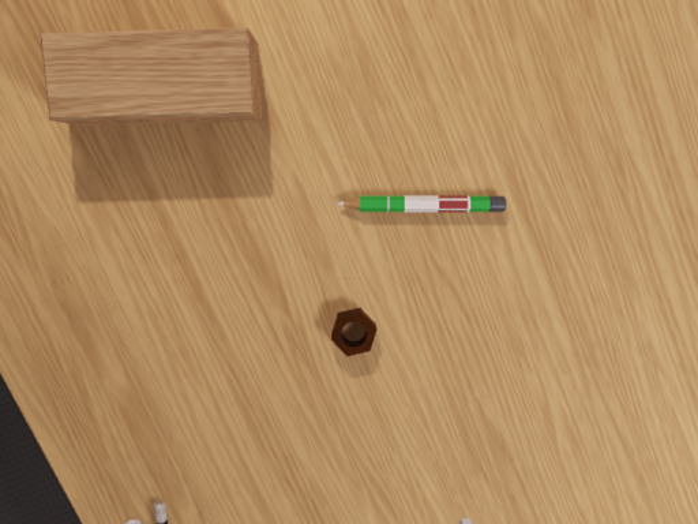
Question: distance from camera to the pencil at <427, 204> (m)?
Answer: Approximately 0.35 m

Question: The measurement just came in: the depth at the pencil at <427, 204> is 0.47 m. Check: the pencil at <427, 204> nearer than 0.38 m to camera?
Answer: No

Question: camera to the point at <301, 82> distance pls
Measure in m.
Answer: Approximately 0.47 m

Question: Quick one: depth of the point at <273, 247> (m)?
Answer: Approximately 0.49 m

